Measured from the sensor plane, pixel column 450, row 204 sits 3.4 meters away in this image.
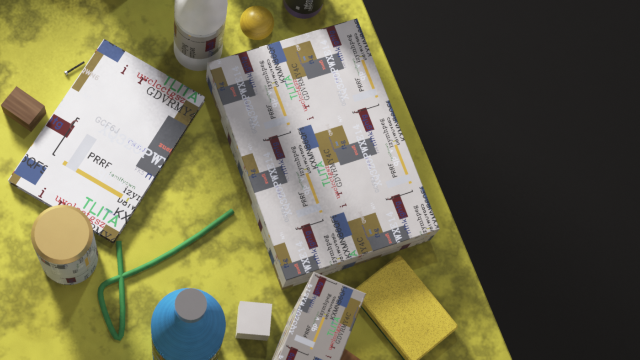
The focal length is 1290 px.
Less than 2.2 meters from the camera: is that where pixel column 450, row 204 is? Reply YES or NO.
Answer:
NO
